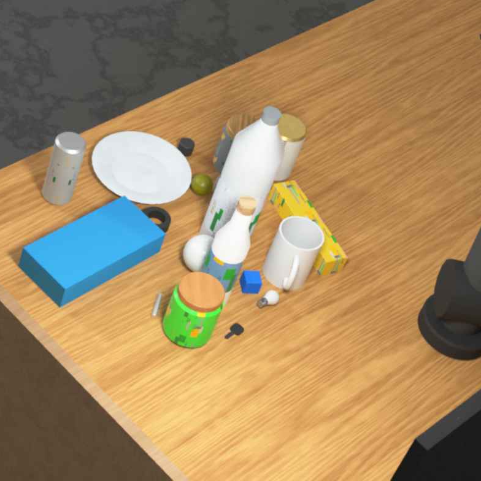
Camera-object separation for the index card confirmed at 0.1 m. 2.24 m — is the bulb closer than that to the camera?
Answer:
no
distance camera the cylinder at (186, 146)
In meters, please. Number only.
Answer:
2.86
